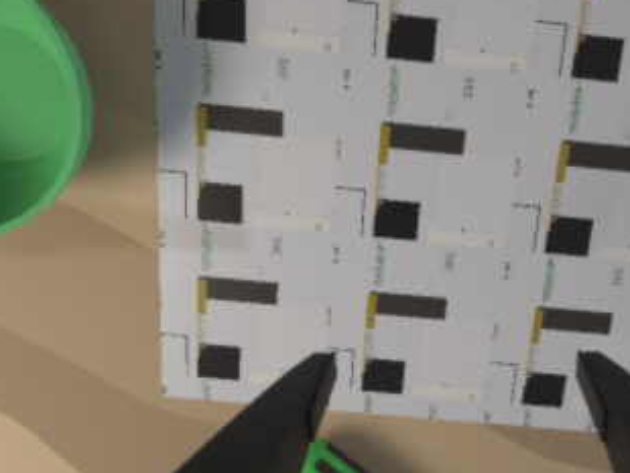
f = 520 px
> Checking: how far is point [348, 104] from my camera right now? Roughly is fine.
approx. 0.21 m
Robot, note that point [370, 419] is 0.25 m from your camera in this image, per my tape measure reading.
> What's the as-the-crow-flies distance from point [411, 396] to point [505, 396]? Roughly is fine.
approx. 0.04 m
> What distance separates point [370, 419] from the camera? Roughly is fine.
0.25 m
